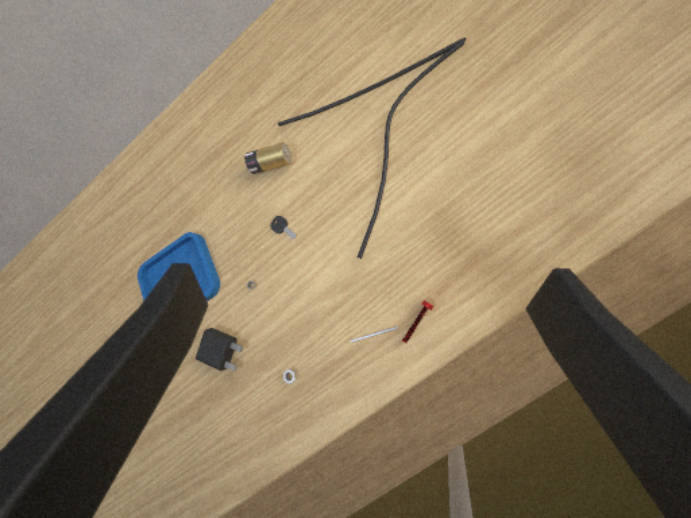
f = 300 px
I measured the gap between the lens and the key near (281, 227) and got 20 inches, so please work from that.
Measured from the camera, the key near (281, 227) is 20 inches away.
